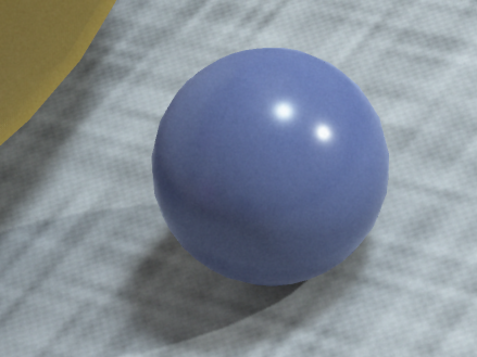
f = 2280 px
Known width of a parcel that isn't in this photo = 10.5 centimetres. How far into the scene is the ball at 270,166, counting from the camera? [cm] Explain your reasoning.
Physical size ≈ 3.9 cm
Endpoints: (152, 167), (388, 167)
Apparent size = 388 − 152 = 236 px
Depth = focal length × physical size ÷ apparent size = 2280 × 3.9 ÷ 236 = 37.7 cm
